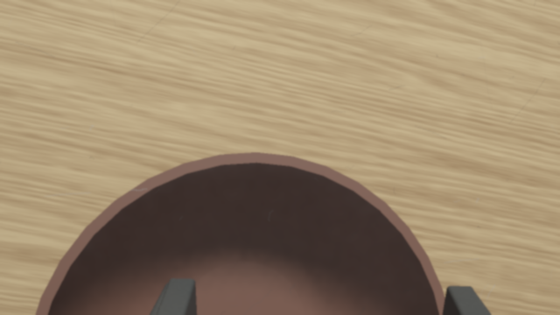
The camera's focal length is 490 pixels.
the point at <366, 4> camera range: 7.7 in.
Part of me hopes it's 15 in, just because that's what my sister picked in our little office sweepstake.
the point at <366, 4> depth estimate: 7.7 in.
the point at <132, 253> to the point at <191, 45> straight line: 3.1 in.
